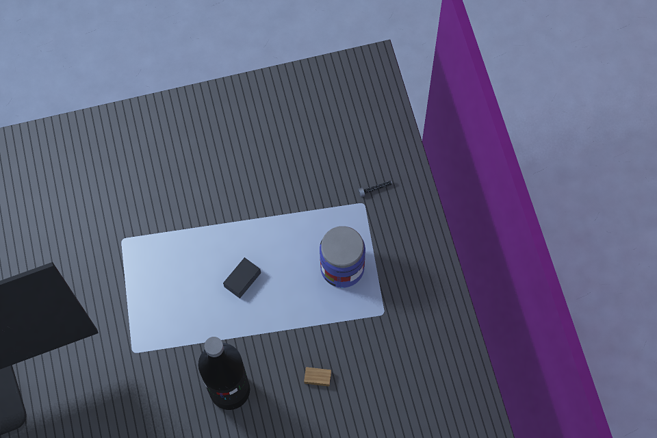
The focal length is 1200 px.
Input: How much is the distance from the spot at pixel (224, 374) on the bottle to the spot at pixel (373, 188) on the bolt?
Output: 0.54 m.
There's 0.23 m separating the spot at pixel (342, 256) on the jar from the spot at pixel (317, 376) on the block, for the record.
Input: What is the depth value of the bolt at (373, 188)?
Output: 2.37 m.
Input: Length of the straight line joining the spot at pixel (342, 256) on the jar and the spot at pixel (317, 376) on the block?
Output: 0.23 m.
